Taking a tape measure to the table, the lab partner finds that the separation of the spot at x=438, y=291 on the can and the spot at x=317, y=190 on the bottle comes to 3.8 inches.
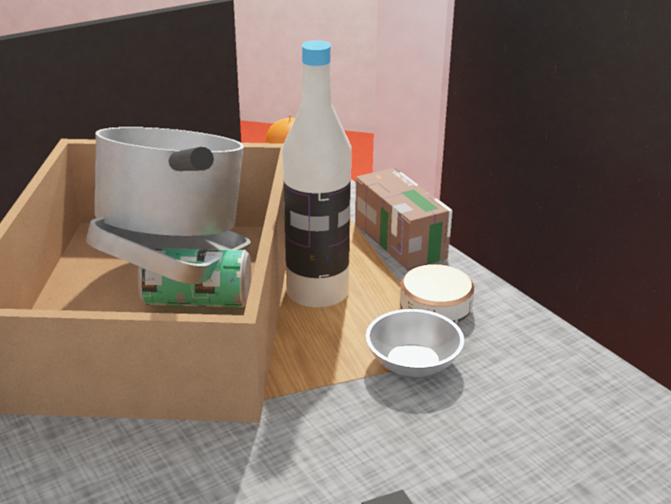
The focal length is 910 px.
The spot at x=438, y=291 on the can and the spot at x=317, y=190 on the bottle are 3.8 inches apart.
